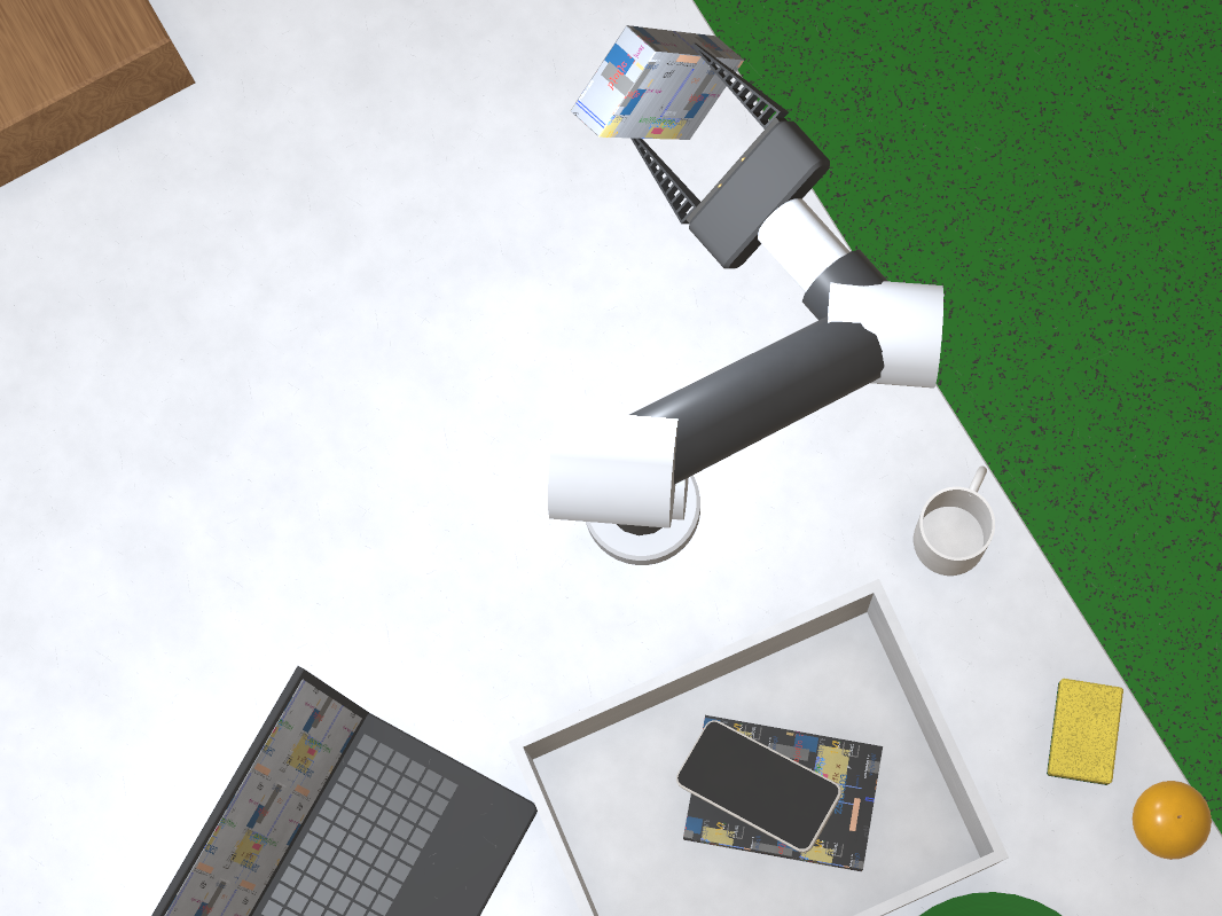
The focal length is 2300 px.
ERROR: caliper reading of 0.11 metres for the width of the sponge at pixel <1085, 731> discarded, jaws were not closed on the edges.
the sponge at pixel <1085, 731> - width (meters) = 0.07
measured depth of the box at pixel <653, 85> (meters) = 2.1
